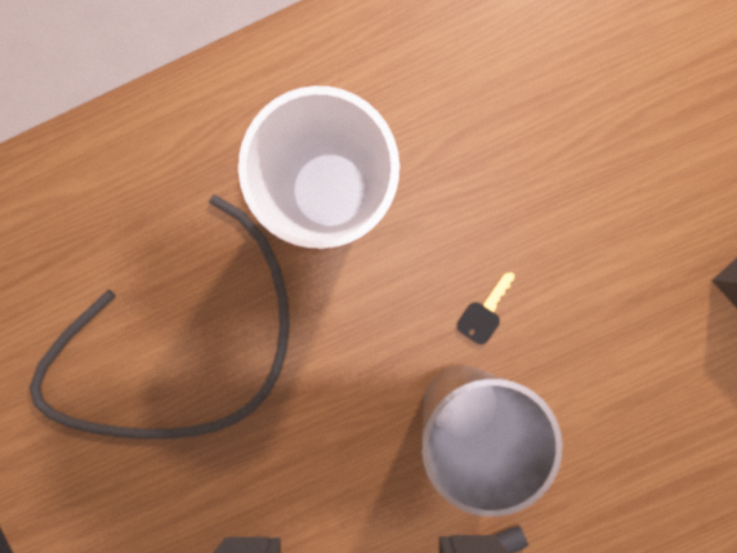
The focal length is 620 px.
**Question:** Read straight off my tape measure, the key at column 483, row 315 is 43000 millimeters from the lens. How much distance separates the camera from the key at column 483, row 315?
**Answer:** That 43000 millimeters doesn't fit this picture. I'd estimate 386 millimeters.

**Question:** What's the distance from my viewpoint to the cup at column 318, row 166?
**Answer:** roughly 379 millimeters

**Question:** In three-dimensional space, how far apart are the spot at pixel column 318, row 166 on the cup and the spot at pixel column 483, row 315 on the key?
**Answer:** roughly 136 millimeters

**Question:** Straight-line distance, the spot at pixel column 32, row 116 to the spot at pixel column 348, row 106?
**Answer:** roughly 1074 millimeters

